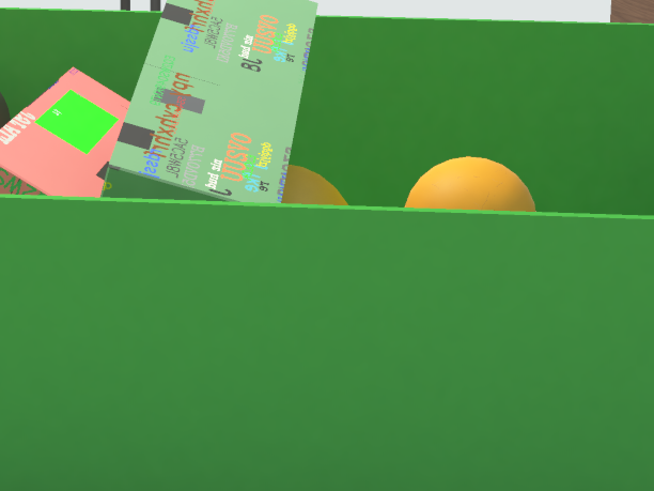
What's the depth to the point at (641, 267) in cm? 63.7
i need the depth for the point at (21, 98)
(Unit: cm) 105.2
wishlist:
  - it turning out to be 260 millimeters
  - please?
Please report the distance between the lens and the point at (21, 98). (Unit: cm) 105.2
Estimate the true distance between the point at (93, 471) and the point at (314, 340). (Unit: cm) 10
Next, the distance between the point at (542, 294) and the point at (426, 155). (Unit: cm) 40.2
